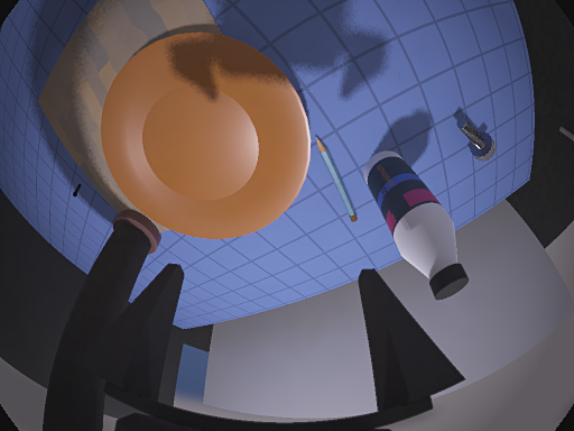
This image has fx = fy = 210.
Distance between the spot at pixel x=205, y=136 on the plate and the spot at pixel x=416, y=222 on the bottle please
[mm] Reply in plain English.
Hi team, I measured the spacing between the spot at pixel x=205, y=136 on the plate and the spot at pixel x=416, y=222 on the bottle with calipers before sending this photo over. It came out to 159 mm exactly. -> It's 159 mm.
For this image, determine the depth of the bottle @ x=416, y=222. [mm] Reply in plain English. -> Depth: 107 mm.
